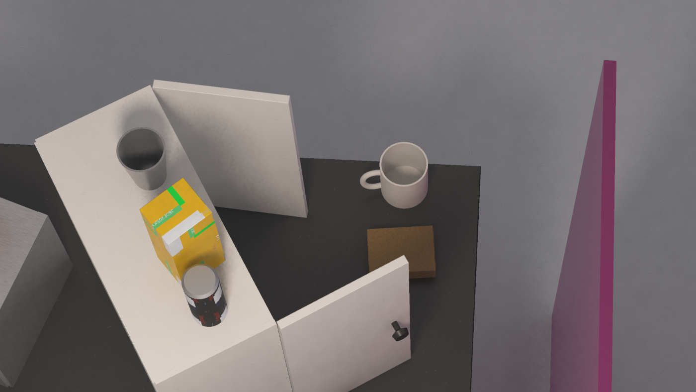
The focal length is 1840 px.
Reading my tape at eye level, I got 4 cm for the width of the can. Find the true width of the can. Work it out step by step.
Real span ≈ 4.0 cm, as given
There's nothing to calculate: the width is 4.0 cm.
